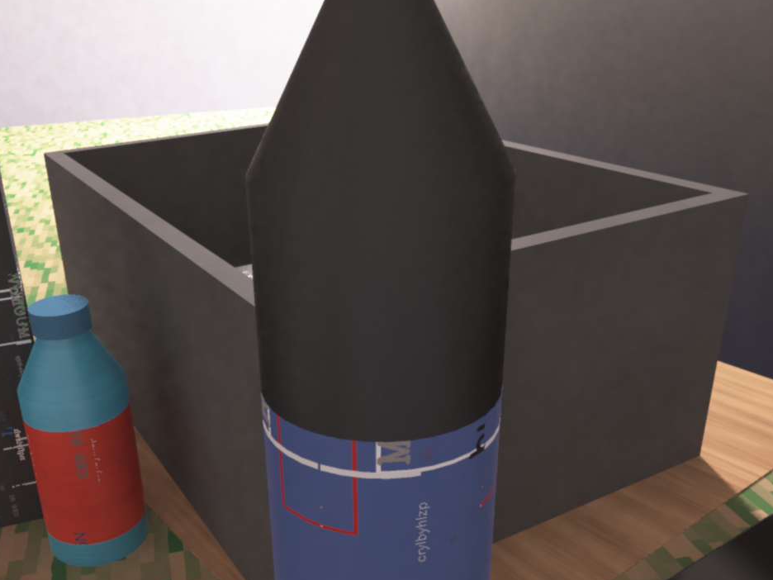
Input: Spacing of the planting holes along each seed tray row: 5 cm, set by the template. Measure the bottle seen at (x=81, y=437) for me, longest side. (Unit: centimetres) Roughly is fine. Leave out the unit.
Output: 15
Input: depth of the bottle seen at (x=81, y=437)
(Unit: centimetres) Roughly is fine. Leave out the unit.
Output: 42
